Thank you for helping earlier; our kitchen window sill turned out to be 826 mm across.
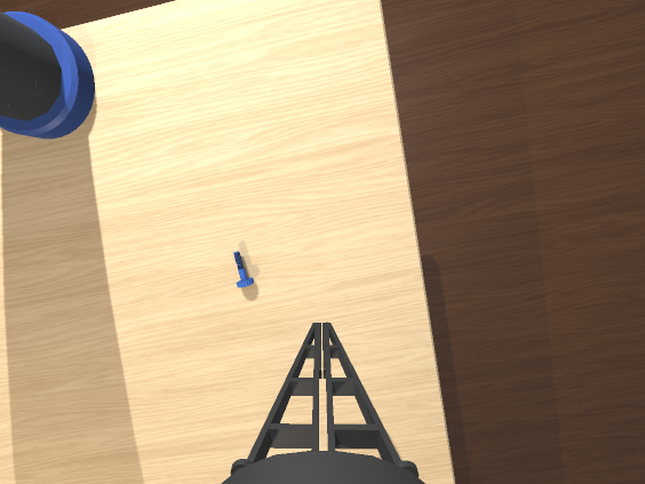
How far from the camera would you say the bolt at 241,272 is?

253 mm

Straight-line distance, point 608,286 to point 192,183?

1210 mm

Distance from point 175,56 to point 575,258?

1137 mm

